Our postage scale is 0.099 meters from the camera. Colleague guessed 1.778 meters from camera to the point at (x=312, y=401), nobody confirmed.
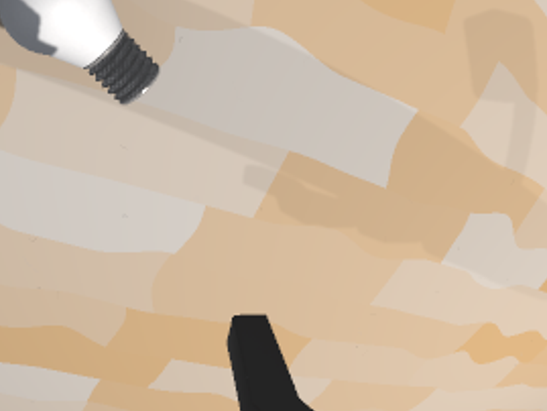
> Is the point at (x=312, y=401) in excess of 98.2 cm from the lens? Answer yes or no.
No.
